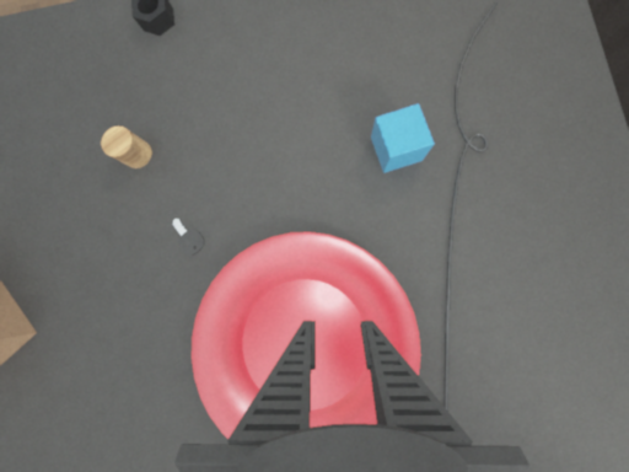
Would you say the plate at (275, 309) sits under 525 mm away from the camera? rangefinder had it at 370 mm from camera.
Yes

